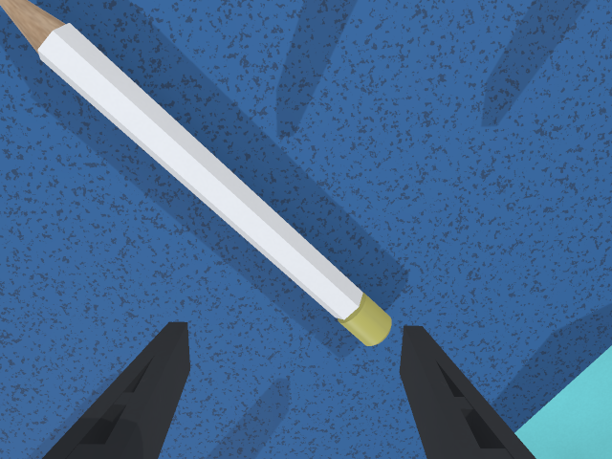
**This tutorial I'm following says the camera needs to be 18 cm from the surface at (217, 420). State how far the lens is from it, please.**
around 14.4 cm

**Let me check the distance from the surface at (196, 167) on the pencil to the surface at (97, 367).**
around 7 cm

